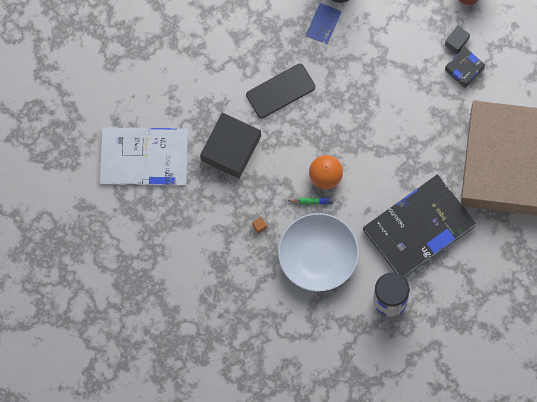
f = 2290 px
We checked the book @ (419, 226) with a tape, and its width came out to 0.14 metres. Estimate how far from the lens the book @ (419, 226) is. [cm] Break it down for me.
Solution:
Physical size = 14.0 cm (given)
Endpoints: (400, 200), (438, 252)
Size in pixels = √((438 − 400)² + (252 − 200)²) = 64 px
Distance = focal length × physical size ÷ size in pixels = 2290 × 14.0 ÷ 64 = 500.9 cm
